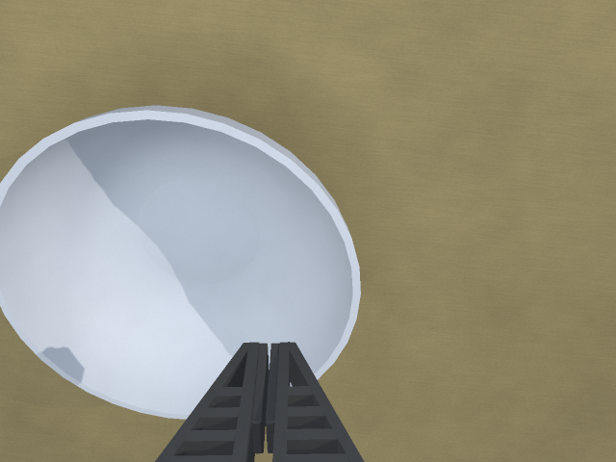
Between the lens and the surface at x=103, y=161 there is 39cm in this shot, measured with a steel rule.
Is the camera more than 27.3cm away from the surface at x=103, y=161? yes
